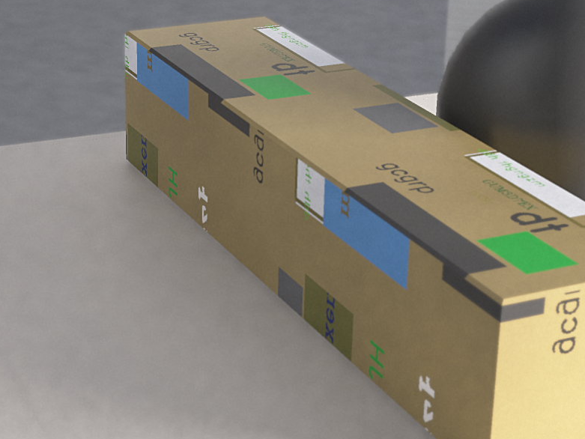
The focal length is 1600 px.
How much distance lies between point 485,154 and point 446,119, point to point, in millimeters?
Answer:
34 mm
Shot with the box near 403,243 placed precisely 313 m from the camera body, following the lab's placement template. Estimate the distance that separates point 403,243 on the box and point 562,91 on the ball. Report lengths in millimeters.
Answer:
72 mm
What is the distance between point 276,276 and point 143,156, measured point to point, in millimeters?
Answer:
84 mm
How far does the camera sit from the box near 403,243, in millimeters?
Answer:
About 313 mm, going by the photo. Is 313 m a typo?
